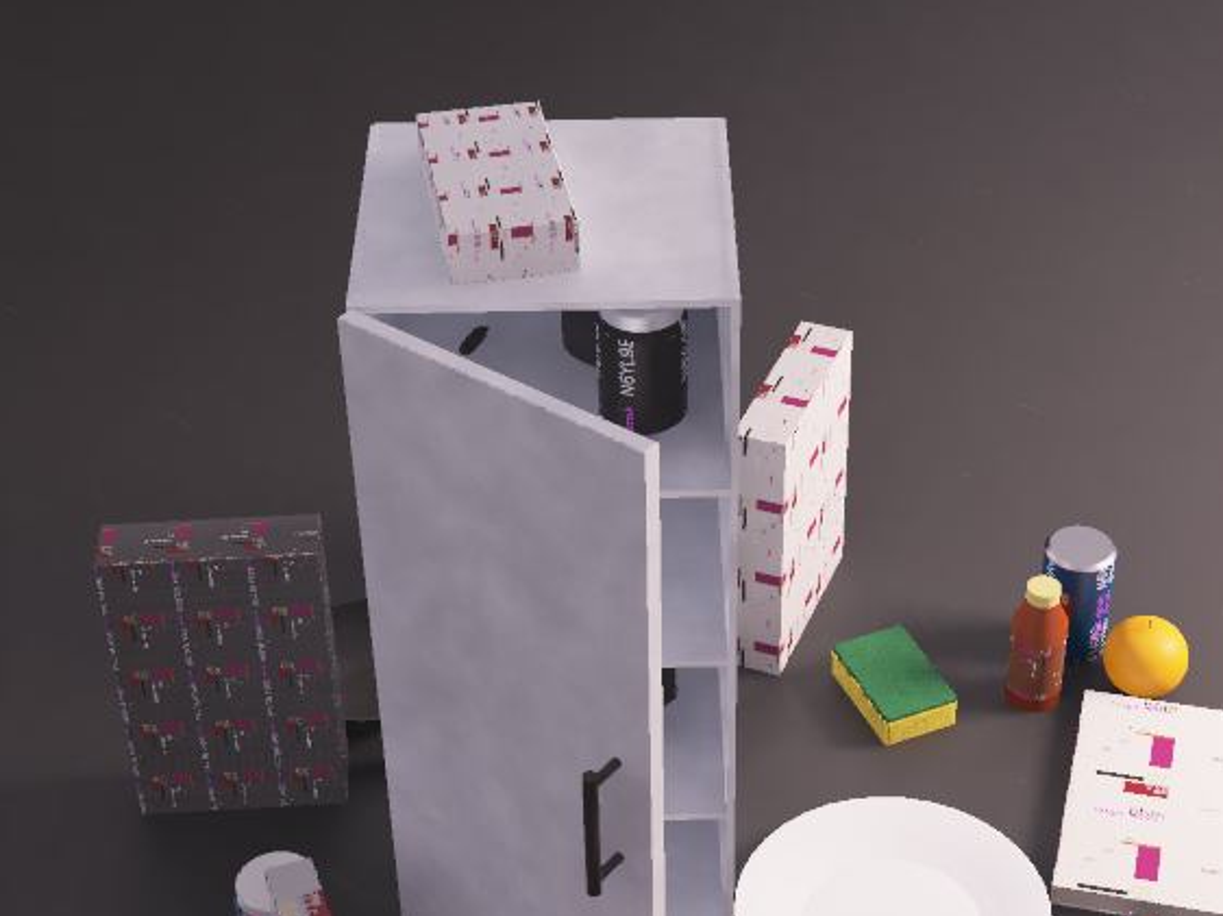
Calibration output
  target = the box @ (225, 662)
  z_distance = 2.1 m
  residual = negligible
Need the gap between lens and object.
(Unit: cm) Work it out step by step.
Distance ≈ 210.0 cm (given)
So the depth is 210.0 cm.
